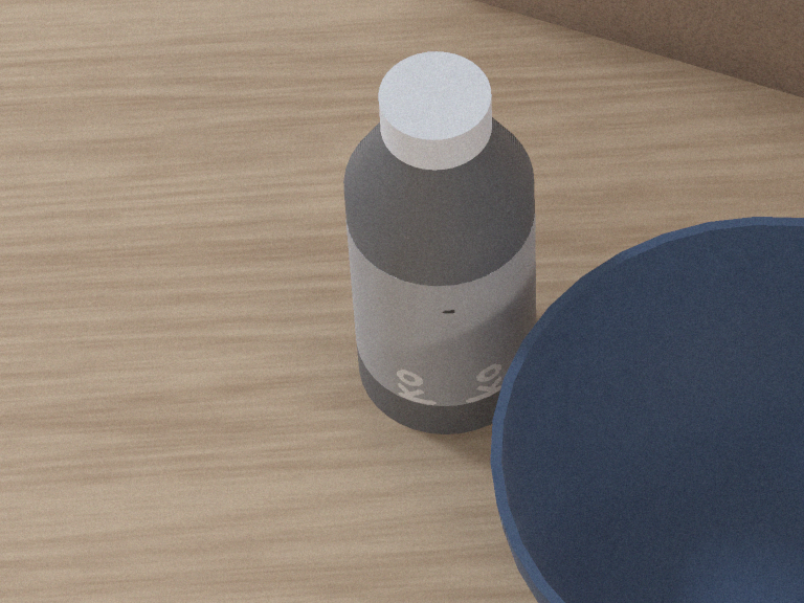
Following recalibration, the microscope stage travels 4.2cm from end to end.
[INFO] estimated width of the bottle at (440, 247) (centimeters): 5.1
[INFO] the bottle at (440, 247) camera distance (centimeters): 93.6
